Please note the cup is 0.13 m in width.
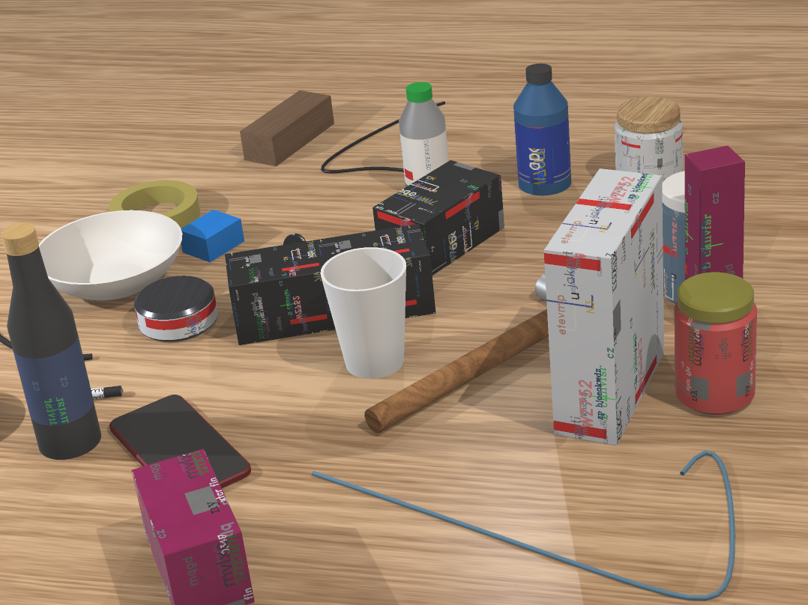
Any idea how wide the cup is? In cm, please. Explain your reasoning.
True size ~ 13.0 cm (from the question)
Answer: 13.0 cm
